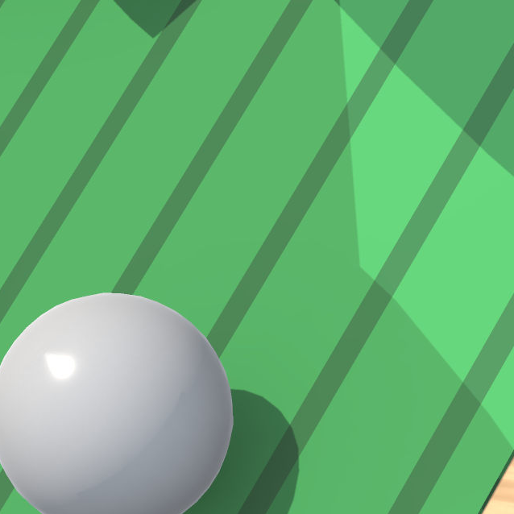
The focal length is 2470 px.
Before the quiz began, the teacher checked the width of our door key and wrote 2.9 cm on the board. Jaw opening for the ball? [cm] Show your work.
Distance ≈ 42.9 cm
Edges: (25, 328), (197, 500)
Size in pixels = sqrt((197 - 25)^2 + (500 - 328)^2) = 243 px
True size = distance * size in pixels / focal length = 42.9 * 243 / 2470 = 4.2 cm
